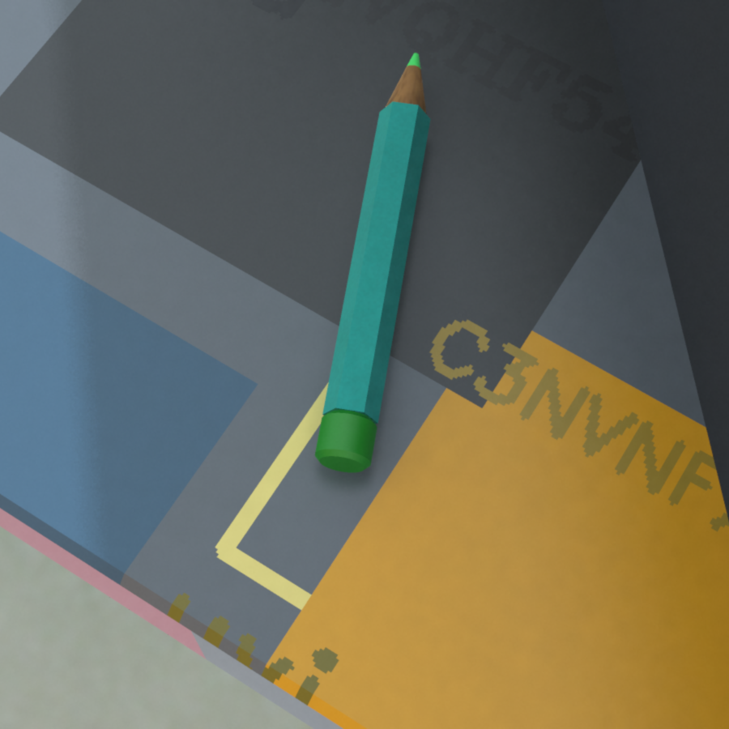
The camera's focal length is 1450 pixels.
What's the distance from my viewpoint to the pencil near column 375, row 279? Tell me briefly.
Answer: Its depth is about 0.276 metres.
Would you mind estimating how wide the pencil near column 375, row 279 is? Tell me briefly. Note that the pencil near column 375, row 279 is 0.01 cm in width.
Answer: That 0.01 cm doesn't fit this picture. I'd estimate 0.01 metres.
